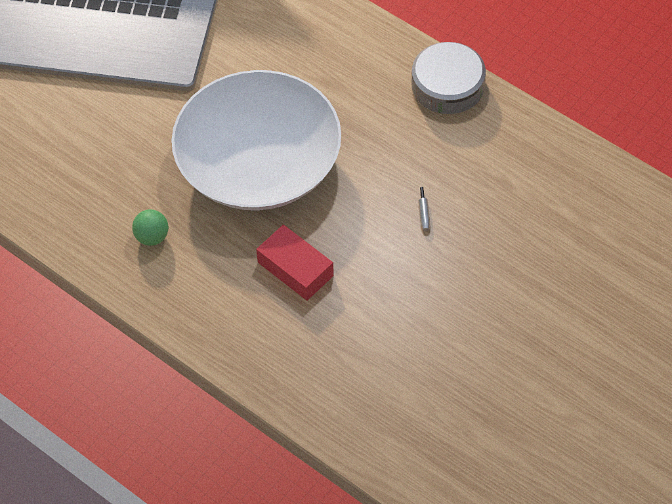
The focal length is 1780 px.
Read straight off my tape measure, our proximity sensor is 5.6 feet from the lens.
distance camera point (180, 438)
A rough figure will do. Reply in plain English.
The camera is 9 feet from point (180, 438).

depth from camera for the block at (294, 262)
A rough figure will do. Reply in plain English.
Maybe 6 feet.

